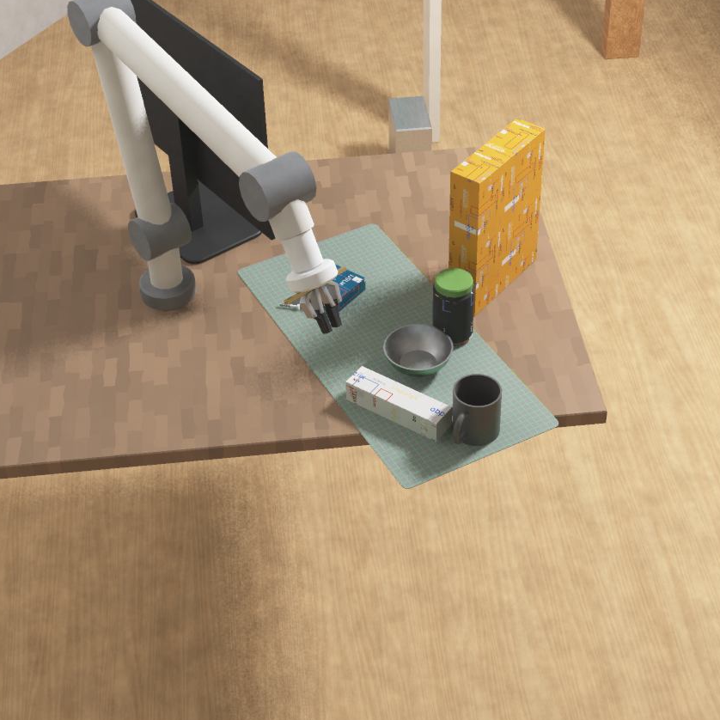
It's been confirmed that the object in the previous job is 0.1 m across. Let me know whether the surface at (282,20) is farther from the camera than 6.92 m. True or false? False.
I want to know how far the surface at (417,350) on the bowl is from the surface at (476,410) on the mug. 0.25 m.
